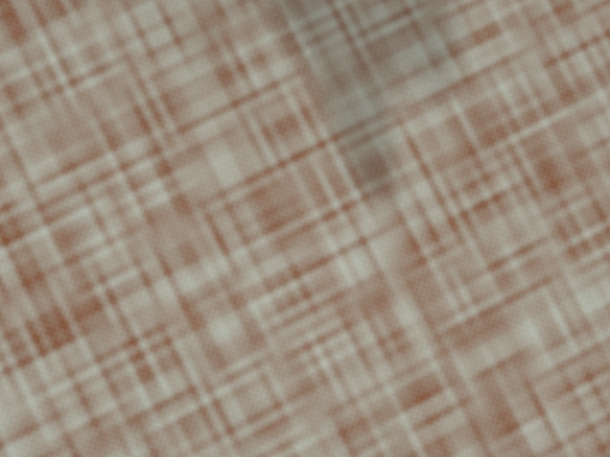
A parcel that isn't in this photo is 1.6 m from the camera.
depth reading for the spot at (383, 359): 0.155 m
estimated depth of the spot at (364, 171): 0.157 m
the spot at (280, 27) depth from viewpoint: 0.156 m
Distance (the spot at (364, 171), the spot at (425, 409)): 0.042 m
